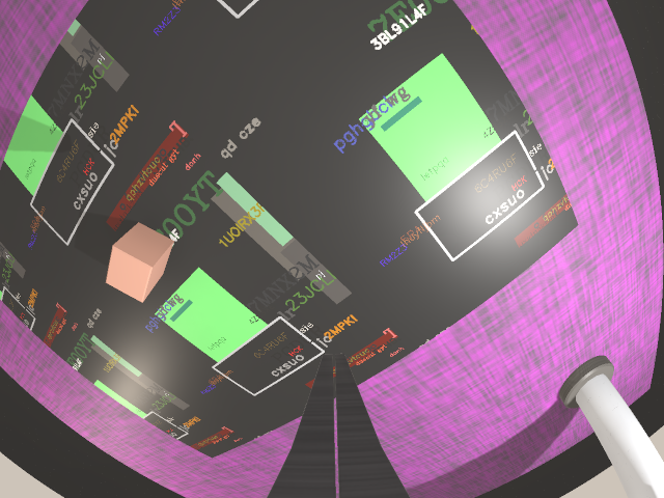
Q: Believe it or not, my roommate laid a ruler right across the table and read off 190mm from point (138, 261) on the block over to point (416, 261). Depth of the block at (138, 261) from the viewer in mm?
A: 186 mm
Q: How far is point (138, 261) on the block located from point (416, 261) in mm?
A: 190 mm
